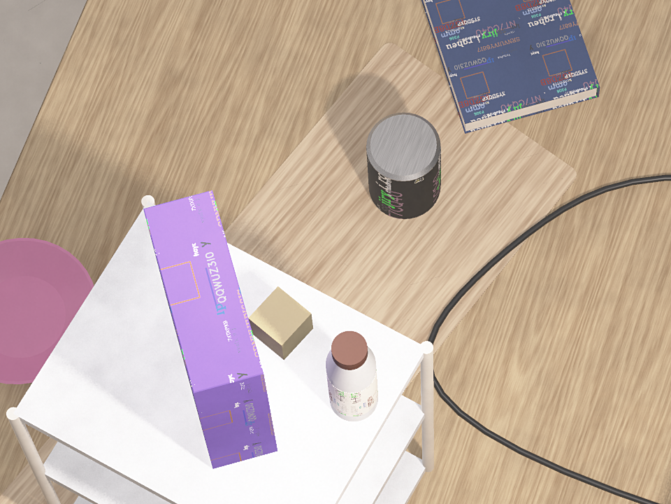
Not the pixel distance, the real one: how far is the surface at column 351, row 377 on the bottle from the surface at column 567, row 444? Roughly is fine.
0.5 m
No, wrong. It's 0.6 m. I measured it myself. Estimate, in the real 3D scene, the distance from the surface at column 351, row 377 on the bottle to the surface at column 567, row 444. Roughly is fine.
0.6 m
